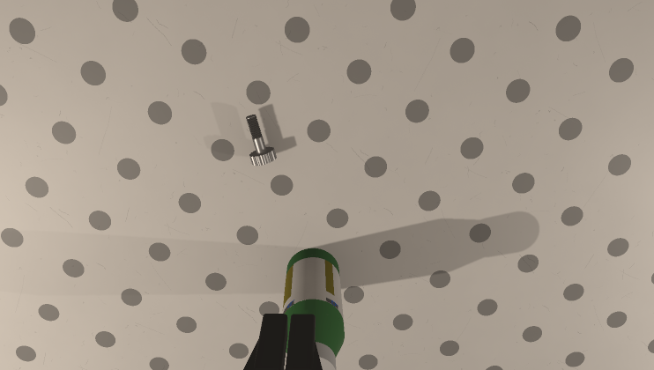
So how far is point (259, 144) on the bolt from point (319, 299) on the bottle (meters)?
About 0.119 m.

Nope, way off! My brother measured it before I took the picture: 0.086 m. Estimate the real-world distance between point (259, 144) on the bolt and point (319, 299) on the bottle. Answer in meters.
0.086 m.

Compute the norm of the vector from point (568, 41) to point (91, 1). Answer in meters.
About 0.241 m.

